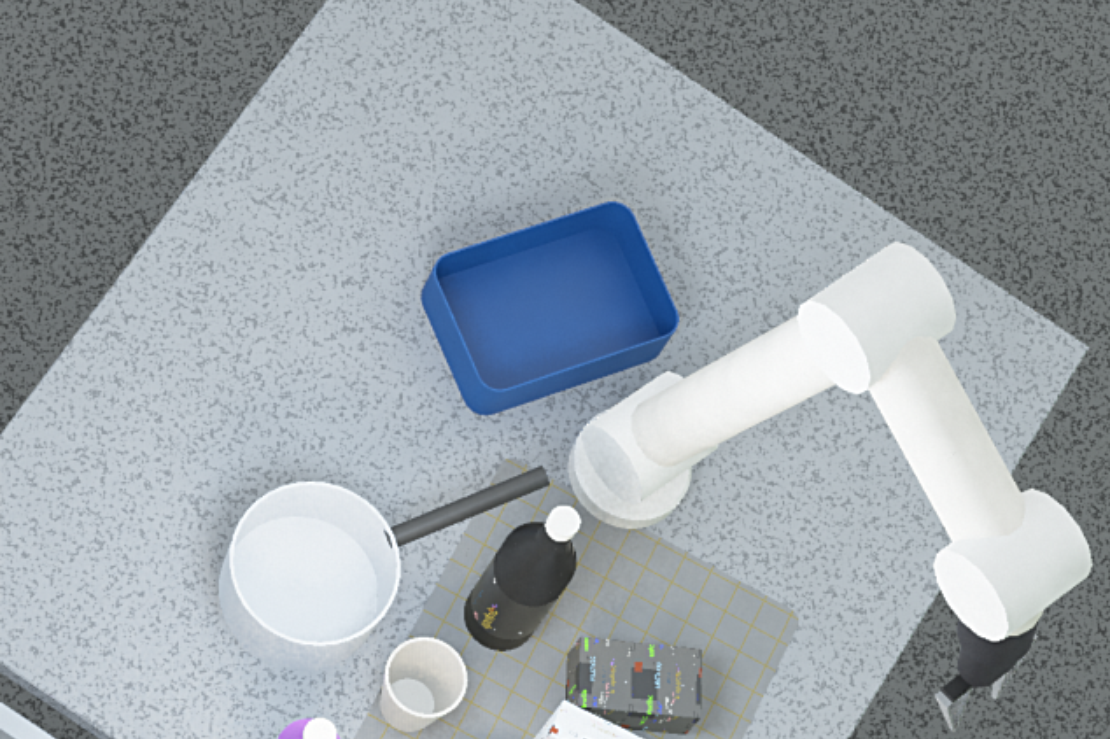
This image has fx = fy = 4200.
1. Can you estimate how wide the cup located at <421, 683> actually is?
0.09 meters.
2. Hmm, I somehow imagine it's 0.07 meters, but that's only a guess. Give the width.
0.09 meters.
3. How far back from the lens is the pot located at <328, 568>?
4.25 meters.
